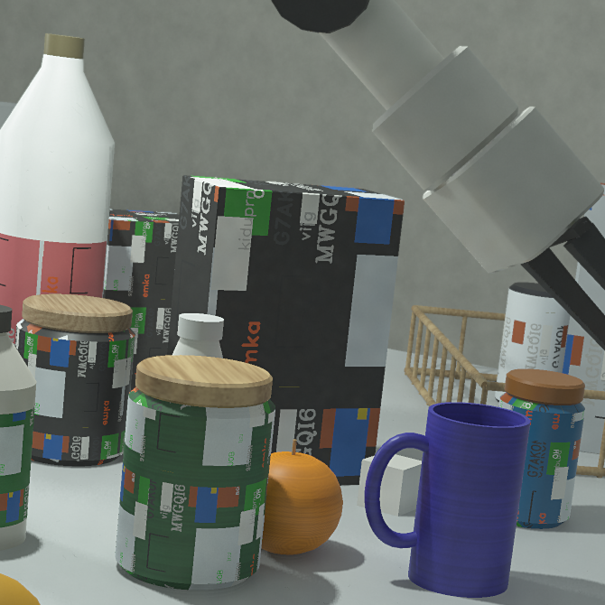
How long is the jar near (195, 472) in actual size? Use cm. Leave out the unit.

14

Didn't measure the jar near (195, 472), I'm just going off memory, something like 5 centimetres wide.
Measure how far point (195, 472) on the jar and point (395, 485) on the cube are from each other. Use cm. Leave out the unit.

25

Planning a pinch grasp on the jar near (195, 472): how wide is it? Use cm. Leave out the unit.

9

